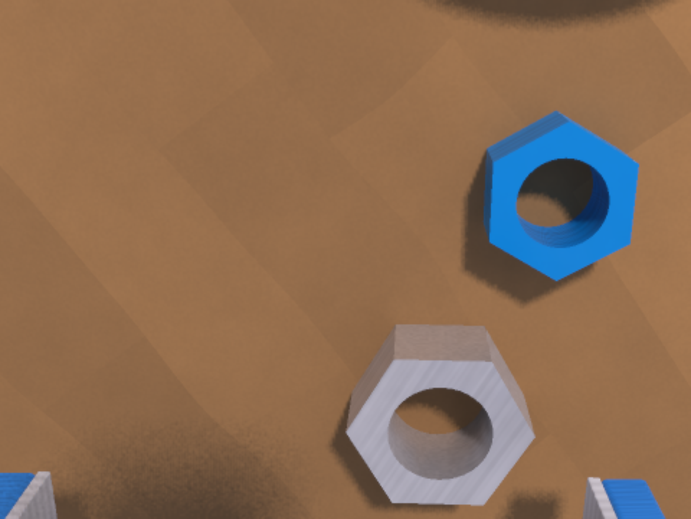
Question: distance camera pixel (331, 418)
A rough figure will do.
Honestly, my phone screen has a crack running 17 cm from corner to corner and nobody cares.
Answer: about 17 cm

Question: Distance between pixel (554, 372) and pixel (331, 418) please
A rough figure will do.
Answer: about 5 cm

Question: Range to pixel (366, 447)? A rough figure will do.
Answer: about 15 cm

